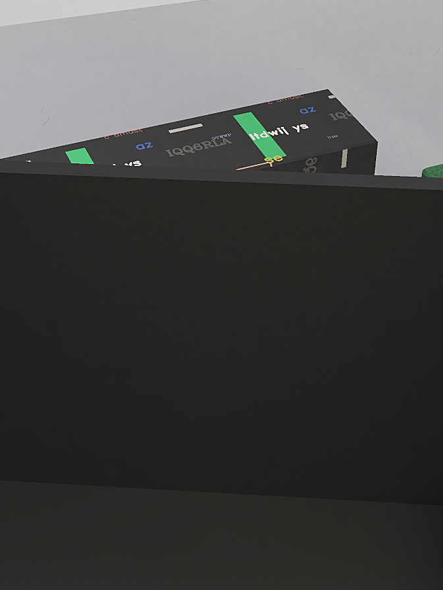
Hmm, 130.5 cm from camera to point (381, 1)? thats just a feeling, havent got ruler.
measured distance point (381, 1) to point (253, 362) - 36.1 cm
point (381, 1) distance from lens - 61.6 cm
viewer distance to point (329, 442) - 33.1 cm
